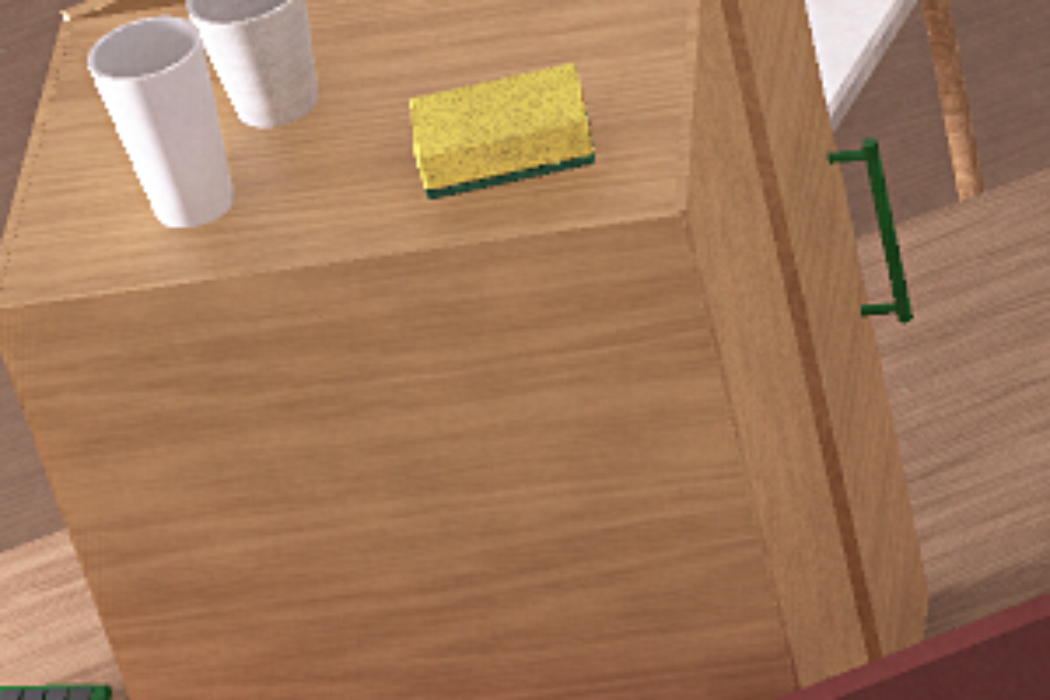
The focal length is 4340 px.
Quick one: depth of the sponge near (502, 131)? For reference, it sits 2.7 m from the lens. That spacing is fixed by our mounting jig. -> 2.7 m
